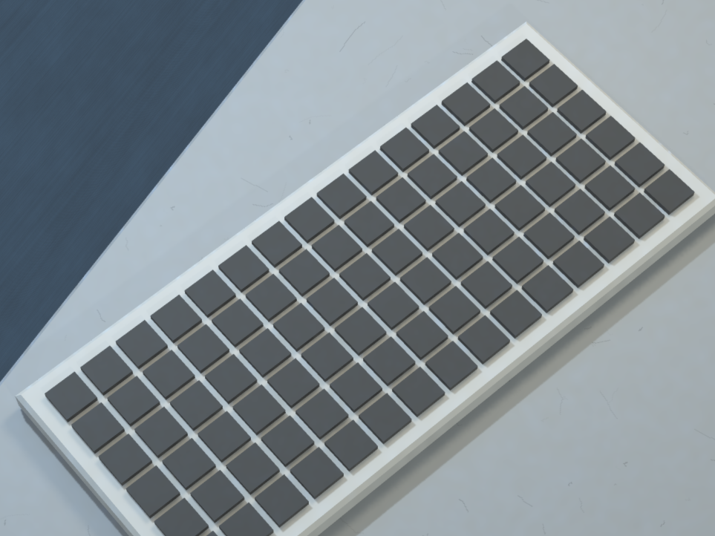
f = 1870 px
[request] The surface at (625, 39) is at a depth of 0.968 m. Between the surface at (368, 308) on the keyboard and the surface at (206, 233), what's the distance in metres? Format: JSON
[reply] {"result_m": 0.094}
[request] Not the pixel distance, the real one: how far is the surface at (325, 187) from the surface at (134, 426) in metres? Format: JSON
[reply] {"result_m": 0.151}
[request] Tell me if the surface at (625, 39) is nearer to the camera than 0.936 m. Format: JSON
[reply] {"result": false}
